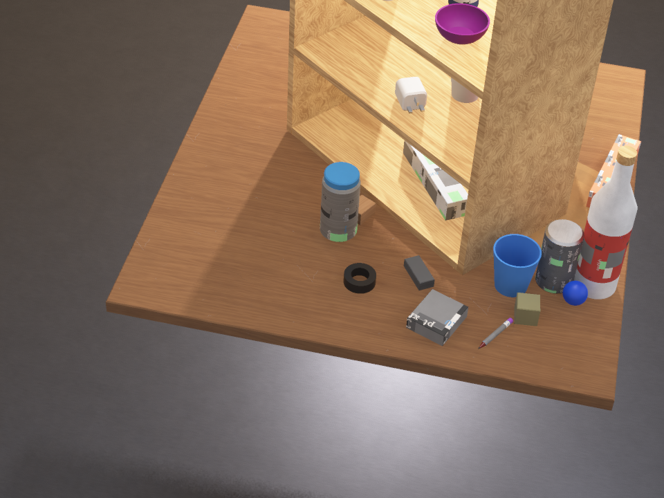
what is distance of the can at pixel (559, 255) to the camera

229 centimetres

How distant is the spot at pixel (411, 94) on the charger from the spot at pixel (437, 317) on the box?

39 centimetres

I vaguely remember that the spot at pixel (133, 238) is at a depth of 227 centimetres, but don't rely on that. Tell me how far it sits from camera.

336 centimetres

